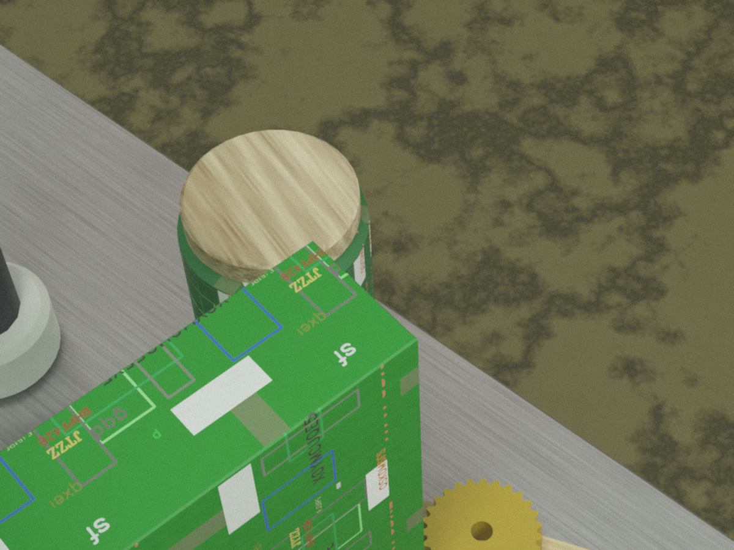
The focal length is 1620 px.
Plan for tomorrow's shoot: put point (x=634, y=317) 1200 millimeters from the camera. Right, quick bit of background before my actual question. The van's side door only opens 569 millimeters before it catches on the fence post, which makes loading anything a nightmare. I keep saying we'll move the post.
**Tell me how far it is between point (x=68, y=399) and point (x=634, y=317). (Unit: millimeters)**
1001 millimeters

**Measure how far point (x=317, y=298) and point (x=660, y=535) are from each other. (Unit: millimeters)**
263 millimeters

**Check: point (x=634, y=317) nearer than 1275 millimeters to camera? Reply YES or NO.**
NO

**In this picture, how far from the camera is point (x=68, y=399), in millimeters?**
826 millimeters

